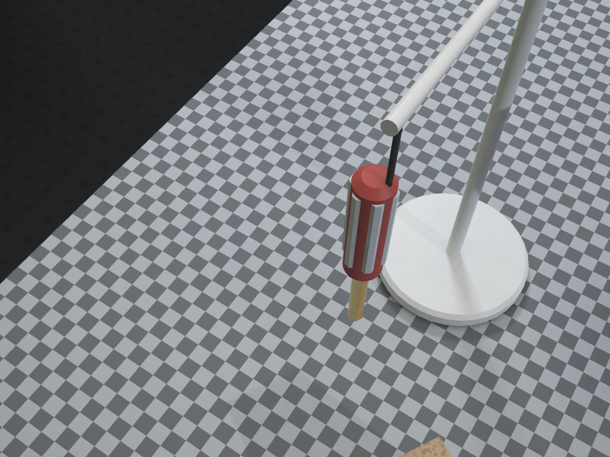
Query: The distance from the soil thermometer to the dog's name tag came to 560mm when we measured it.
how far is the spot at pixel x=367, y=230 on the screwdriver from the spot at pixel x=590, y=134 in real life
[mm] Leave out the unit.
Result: 444
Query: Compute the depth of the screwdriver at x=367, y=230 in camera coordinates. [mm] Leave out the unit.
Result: 251
